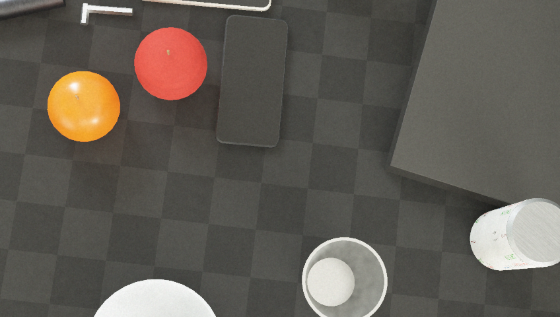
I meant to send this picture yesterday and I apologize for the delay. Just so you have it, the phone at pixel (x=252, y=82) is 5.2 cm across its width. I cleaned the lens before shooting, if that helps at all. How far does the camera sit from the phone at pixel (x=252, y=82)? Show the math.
Physical size ≈ 5.2 cm (as stated)
Opposite edges: (220, 78), (283, 84)
Size in the image = √((283 − 220)² + (84 − 78)²) = 63 px
Focal length ≈ 780 px
Depth = focal length × physical size / size in the image = 780 × 5.2 / 63 = 64.4 cm
